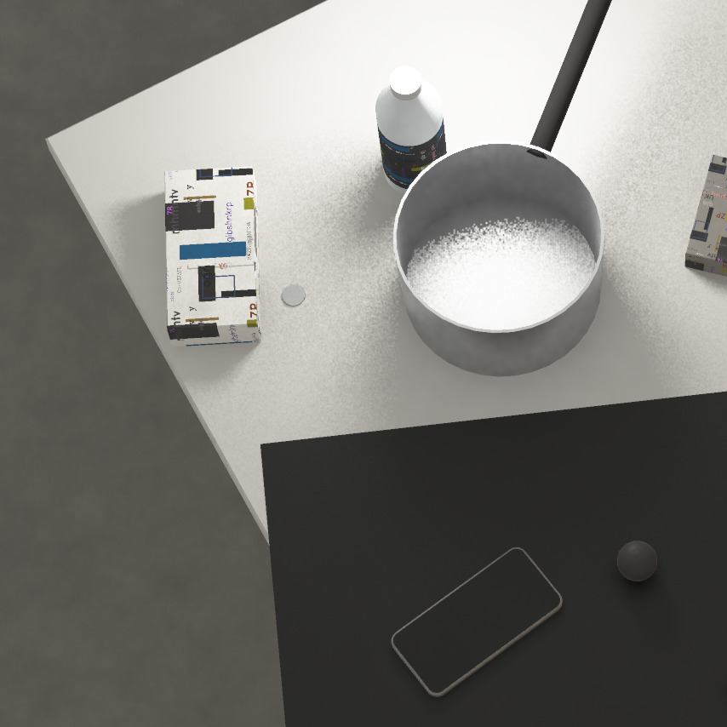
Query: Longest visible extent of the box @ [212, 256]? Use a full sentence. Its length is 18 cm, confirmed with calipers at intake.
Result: The overall length of the box @ [212, 256] works out to 18 cm.
